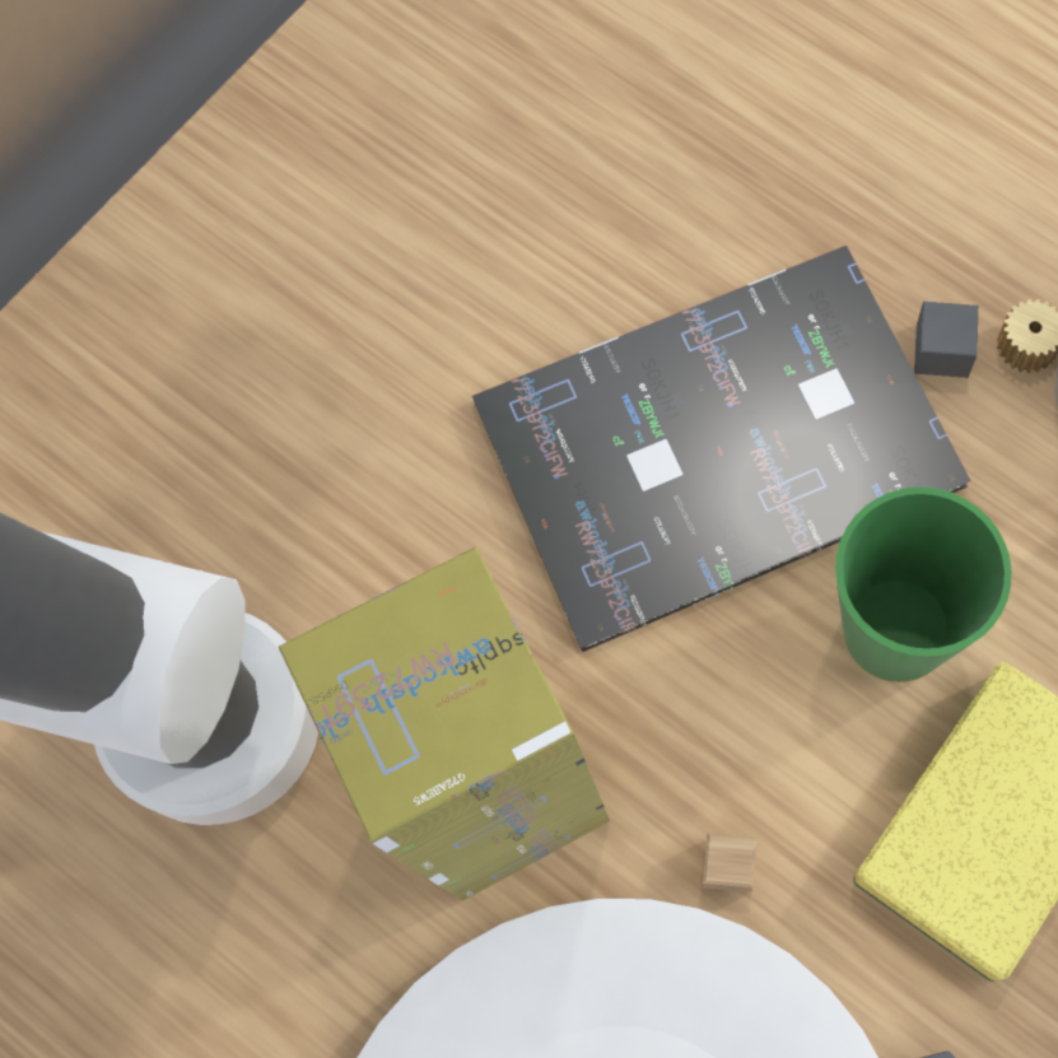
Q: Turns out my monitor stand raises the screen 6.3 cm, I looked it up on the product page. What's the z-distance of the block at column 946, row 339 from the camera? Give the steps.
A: Physical size ~ 2.8 cm
Edges: (915, 337), (976, 341)
Size in the image = sqrt((976 - 915)**2 + (341 - 337)**2) = 61 px
Focal length ~ 1600 px
Depth = focal length * physical size / size in the image = 1600 * 2.8 / 61 = 73.4 cm
